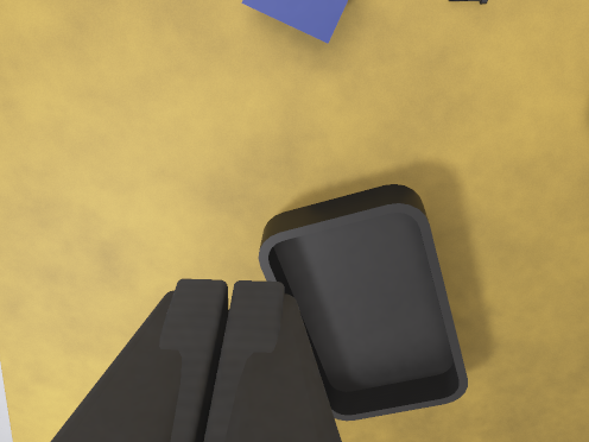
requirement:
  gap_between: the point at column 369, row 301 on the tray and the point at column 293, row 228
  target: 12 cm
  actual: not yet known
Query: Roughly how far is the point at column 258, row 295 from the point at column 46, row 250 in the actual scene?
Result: Around 38.1 cm
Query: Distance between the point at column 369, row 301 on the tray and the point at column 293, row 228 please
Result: Around 9.8 cm
